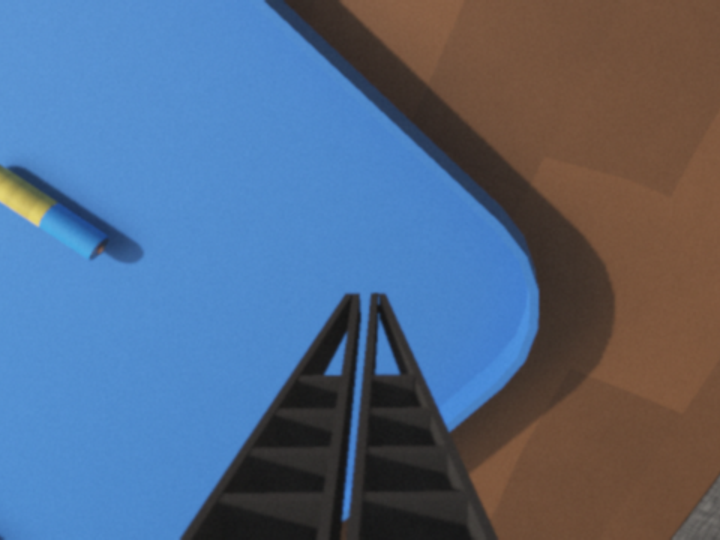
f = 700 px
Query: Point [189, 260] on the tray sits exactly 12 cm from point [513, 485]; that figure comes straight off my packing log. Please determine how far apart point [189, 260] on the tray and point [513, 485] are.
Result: 12 cm.
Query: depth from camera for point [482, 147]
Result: Roughly 18 cm.
